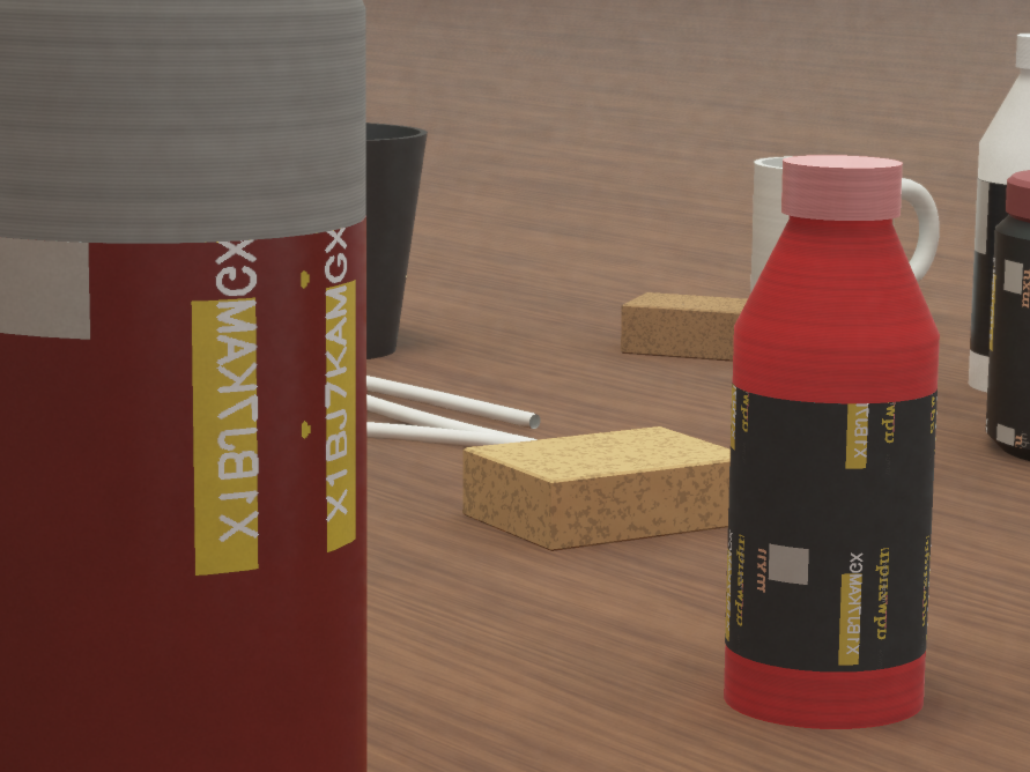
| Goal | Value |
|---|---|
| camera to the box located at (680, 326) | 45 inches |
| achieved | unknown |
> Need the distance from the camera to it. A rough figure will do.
48 inches
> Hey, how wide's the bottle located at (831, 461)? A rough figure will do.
2 inches
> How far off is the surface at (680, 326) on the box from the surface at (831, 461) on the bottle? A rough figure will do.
21 inches
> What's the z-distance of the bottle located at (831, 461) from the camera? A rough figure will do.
27 inches
